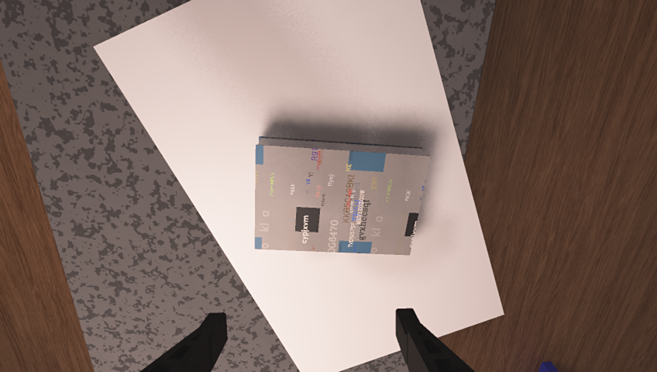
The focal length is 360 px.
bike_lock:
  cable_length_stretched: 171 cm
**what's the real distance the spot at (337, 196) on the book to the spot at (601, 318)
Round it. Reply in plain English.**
A straight line from the spot at (337, 196) on the book to the spot at (601, 318) would be 179 cm long.

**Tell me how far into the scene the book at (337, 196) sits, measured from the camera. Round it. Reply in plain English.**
The camera is separated from the book at (337, 196) by 43 cm.

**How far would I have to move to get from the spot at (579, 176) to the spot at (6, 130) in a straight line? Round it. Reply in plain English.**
The distance from the spot at (579, 176) to the spot at (6, 130) is 194 cm.

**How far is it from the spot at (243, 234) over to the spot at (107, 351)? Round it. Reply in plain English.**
The direct distance between the spot at (243, 234) and the spot at (107, 351) works out to 30 cm.

